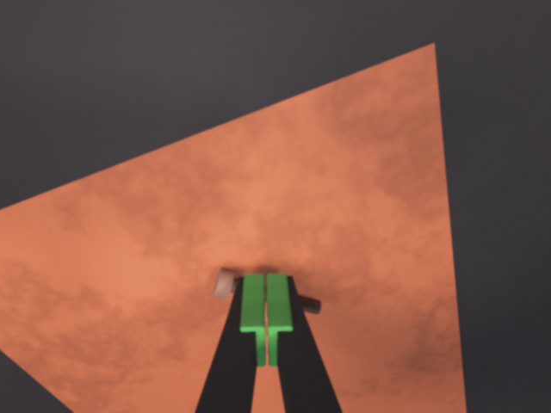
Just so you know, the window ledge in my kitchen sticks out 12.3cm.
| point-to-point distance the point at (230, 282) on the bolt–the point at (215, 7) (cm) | 8.6 |
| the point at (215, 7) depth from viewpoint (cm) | 7.9 |
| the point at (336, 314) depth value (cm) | 13.3 |
